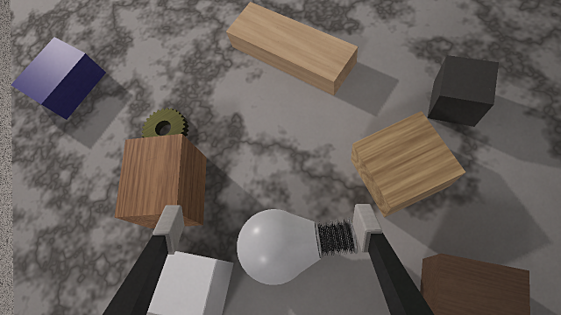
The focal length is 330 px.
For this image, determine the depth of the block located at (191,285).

Roughly 22.3 cm.

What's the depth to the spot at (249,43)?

Approximately 31.2 cm.

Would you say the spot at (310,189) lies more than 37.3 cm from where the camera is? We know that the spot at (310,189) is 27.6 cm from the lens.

Nope

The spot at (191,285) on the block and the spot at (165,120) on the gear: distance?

15.7 cm

